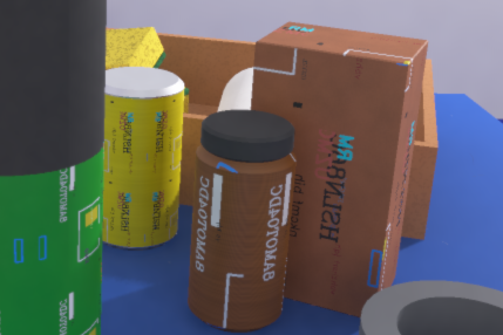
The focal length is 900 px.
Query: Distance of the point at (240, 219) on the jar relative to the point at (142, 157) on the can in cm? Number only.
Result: 12.1
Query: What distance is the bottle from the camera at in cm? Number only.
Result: 37.7
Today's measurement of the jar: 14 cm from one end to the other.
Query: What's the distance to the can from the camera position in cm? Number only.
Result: 64.7
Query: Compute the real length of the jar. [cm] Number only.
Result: 14
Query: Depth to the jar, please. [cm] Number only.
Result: 54.2
